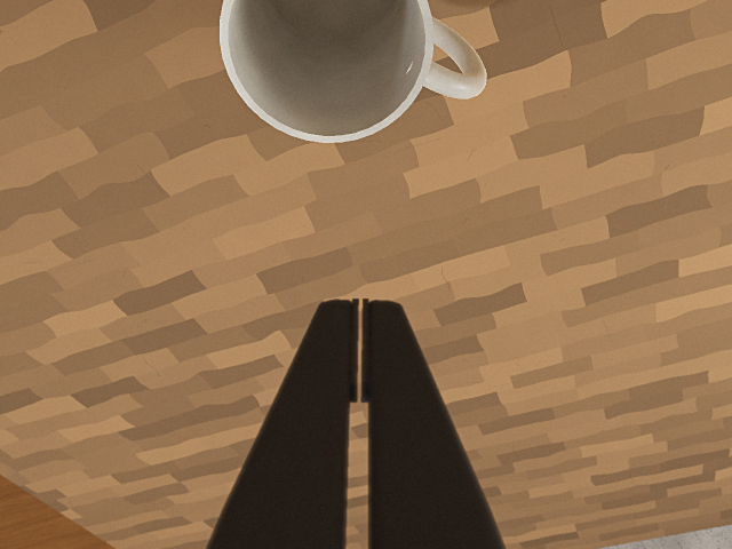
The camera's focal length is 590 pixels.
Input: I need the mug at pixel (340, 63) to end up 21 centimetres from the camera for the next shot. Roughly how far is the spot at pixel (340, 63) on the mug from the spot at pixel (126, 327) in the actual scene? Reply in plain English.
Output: They're about 28 centimetres apart.
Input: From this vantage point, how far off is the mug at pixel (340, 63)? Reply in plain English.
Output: I'd say 29 centimetres.
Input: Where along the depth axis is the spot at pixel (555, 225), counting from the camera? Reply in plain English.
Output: About 40 centimetres.
